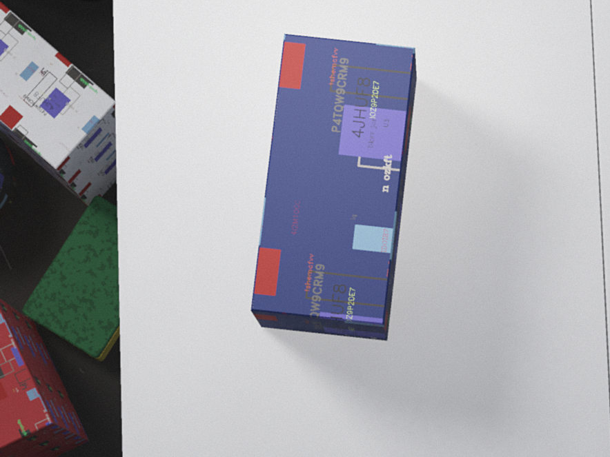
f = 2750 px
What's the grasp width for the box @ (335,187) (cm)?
about 6 centimetres

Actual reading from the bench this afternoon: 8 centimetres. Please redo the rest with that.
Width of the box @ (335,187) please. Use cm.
8 centimetres

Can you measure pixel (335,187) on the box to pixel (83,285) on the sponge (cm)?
about 77 centimetres

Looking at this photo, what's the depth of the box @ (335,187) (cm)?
about 160 centimetres

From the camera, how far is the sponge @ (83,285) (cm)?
about 233 centimetres

